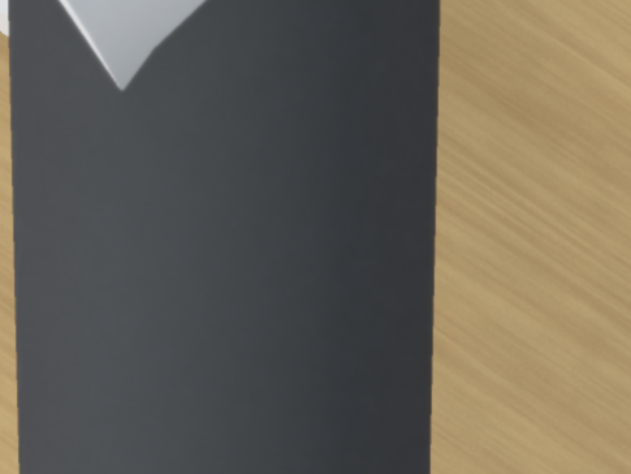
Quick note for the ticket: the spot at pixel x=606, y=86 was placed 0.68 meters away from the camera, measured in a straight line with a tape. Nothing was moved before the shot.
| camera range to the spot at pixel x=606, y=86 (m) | 0.68 |
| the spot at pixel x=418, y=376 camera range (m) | 0.417 |
